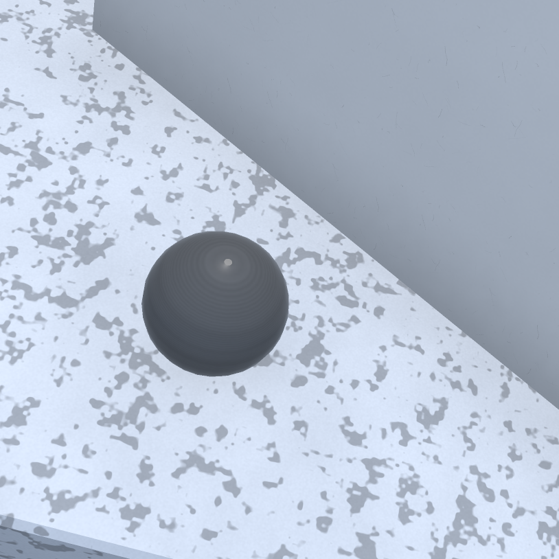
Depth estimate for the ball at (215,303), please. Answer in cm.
24.7 cm
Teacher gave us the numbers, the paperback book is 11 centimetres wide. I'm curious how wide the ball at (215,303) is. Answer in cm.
3.8 cm
